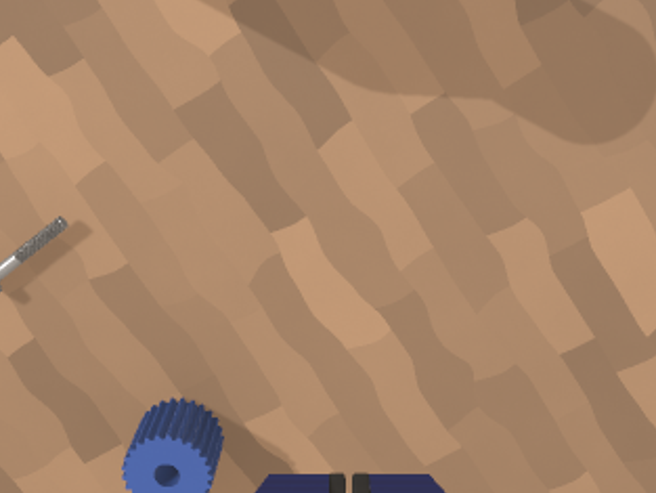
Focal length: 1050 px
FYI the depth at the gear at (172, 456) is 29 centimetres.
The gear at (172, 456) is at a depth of 29 centimetres.
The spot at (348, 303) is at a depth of 30 centimetres.
